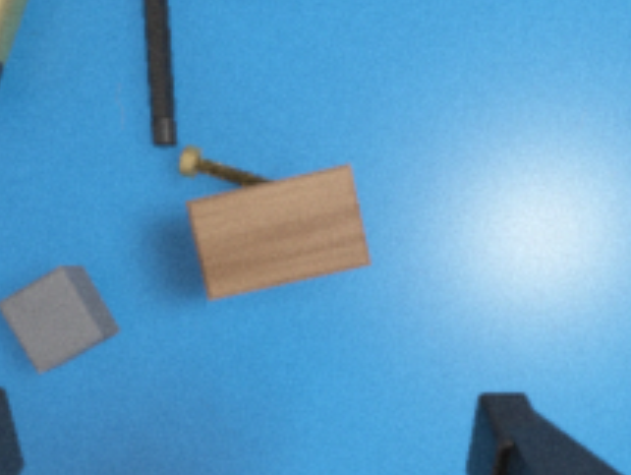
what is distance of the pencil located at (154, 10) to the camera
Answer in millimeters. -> around 243 mm
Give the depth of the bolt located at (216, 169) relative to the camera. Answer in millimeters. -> around 241 mm
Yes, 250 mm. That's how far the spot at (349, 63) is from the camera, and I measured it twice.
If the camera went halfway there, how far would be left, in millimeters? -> 125 mm
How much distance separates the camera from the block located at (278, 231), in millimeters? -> around 200 mm
